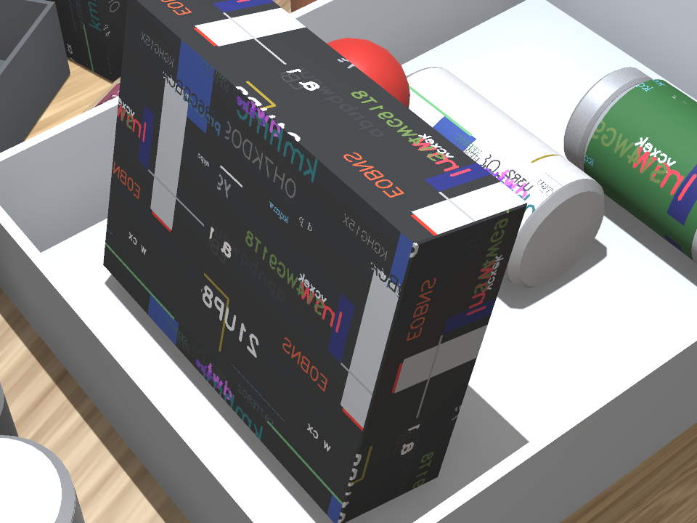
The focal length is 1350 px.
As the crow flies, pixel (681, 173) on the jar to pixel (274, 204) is 23 cm.
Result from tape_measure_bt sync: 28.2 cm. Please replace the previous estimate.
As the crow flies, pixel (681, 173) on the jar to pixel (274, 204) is 28.2 cm.
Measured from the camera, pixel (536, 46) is 102.9 cm away.
